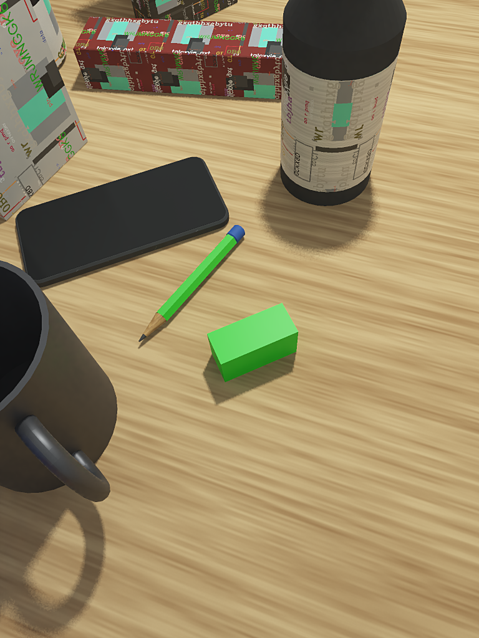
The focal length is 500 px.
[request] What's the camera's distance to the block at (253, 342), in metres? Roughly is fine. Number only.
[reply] 0.29
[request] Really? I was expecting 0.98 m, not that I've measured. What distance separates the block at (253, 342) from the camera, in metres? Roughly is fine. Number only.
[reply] 0.29
